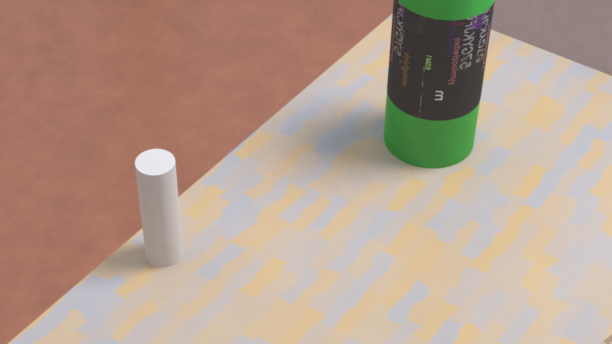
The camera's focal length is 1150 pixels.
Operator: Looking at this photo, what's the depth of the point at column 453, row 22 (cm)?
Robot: 66.6 cm.
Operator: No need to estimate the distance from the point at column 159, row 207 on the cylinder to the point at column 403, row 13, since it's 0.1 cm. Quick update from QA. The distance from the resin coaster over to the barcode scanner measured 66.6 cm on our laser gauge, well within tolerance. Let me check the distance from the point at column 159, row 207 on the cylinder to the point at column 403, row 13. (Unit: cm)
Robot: 0.1 cm can't be right. It looks like about 18.3 cm.
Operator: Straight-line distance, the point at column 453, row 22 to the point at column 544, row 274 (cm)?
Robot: 15.7 cm.
